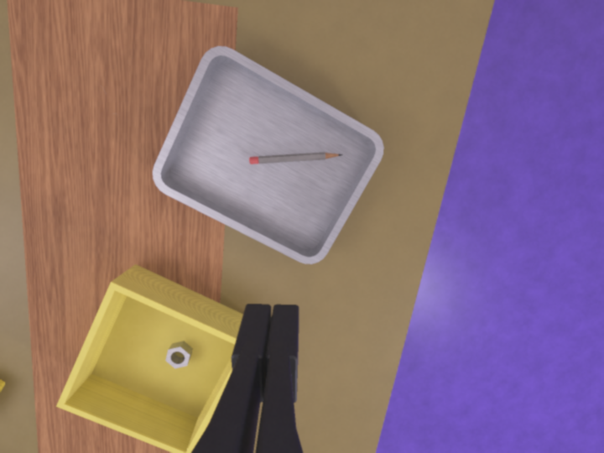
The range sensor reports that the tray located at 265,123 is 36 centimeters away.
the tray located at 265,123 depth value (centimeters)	36
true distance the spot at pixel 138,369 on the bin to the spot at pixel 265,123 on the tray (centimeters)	32.9
